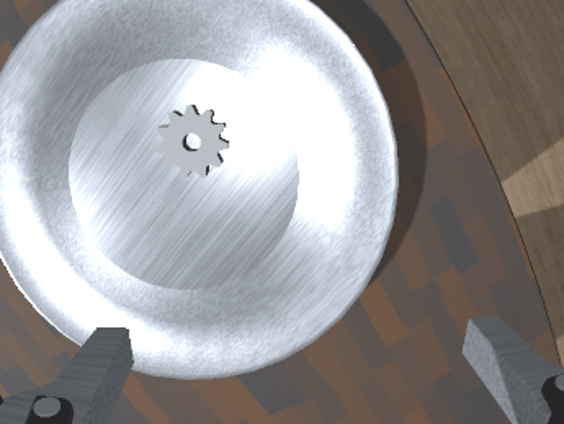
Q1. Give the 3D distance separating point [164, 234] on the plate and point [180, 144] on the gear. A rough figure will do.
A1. approximately 0.05 m

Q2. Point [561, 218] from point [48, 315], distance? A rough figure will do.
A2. approximately 1.34 m

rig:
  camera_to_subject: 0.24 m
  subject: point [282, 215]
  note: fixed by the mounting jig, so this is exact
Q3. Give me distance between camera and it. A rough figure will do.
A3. 0.24 m

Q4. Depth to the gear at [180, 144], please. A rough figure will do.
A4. approximately 0.22 m

